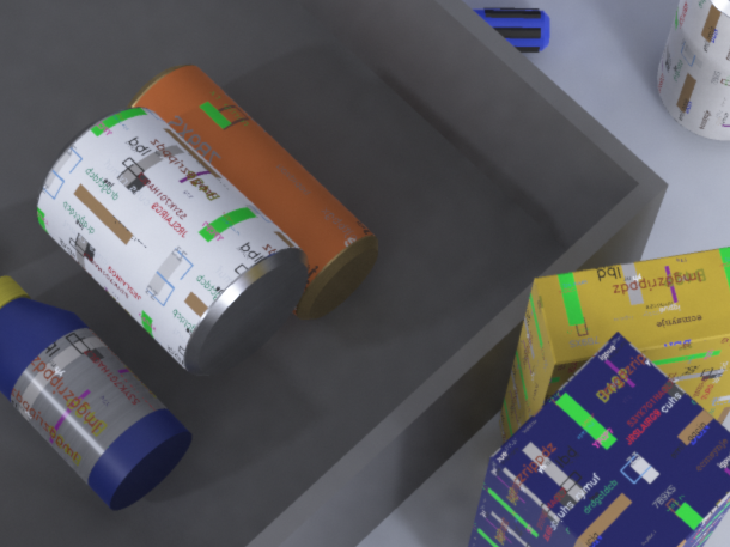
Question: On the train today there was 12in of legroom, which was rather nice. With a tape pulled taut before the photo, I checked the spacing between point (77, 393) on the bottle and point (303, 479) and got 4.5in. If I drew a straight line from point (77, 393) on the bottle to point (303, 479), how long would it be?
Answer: 4.5in

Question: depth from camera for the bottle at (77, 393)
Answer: 33.9in

